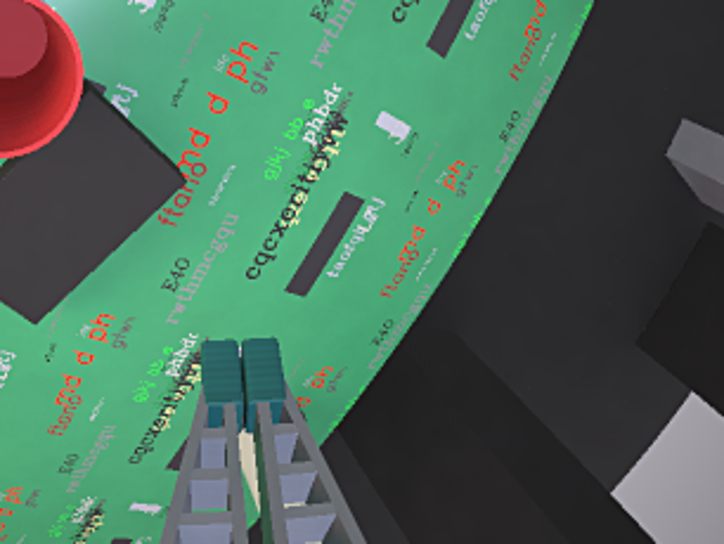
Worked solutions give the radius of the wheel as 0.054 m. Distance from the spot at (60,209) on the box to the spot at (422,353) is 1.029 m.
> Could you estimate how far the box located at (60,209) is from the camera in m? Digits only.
0.299
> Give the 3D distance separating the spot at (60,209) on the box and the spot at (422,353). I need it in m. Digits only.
1.029
